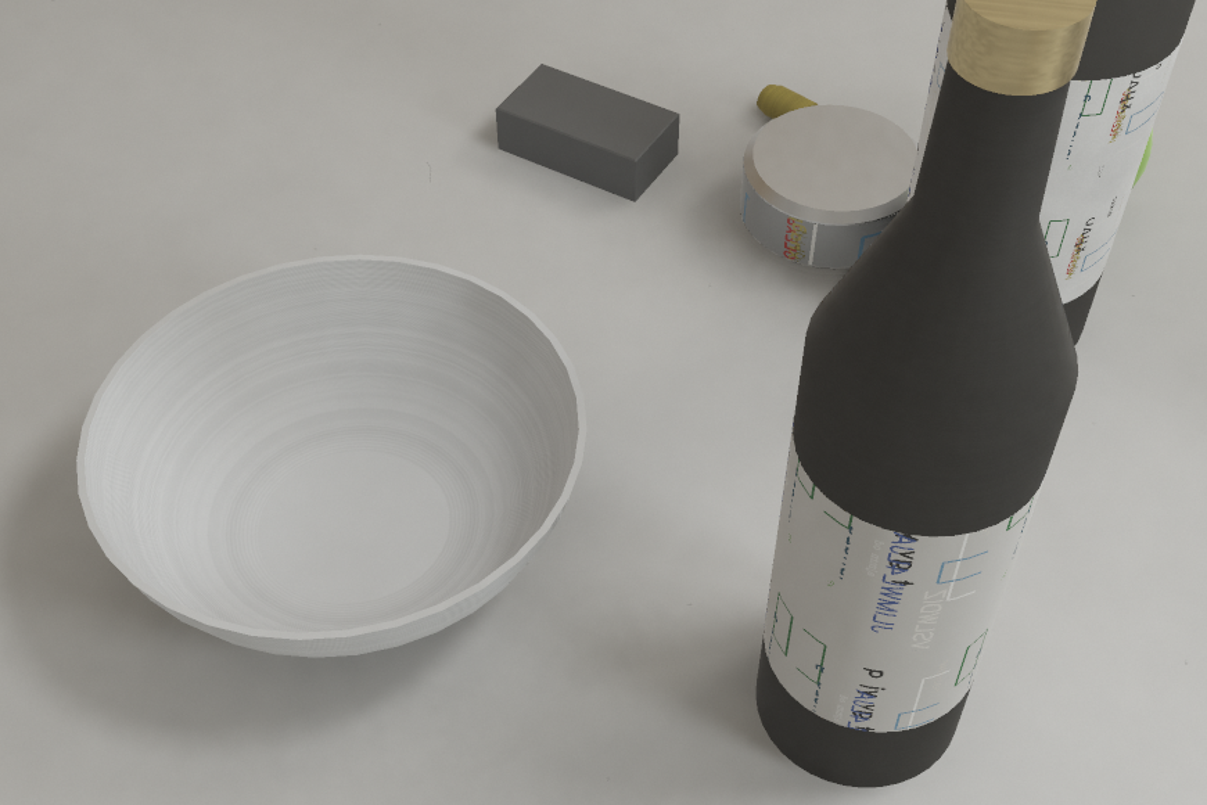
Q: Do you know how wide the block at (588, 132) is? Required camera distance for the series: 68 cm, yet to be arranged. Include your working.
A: Distance ≈ 76.6 cm
Endpoints: (570, 176), (603, 86)
Size in the image = √((603 − 570)² + (176 − 86)²) = 96 px
Focal length ≈ 1550 px
Real size = distance × size in the image ÷ focal length = 76.6 × 96 ÷ 1550 = 4.7 cm
